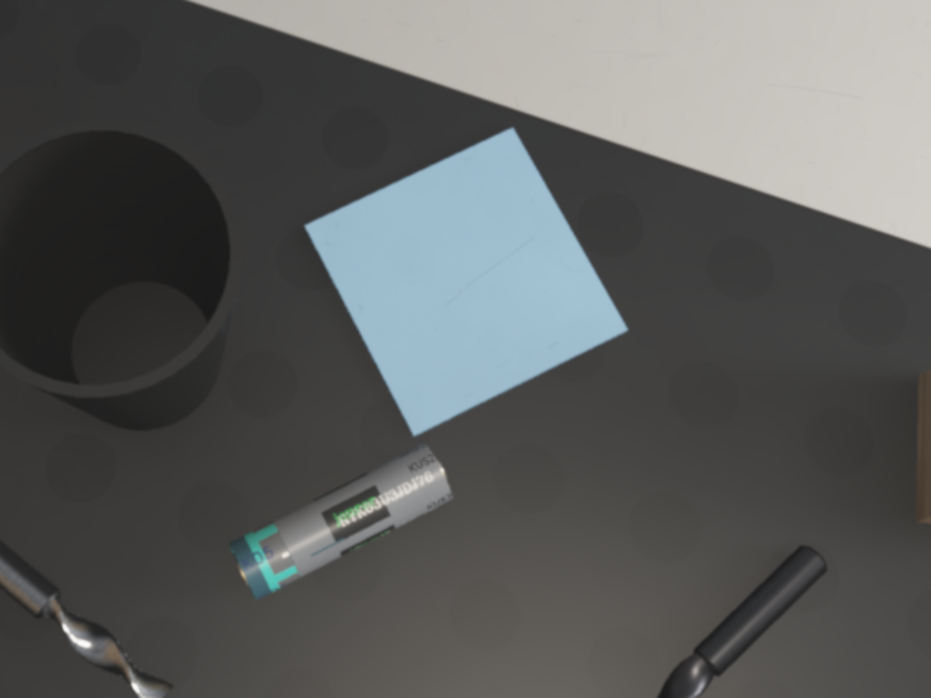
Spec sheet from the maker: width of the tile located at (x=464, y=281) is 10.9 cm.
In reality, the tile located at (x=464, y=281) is 10.9 cm wide.
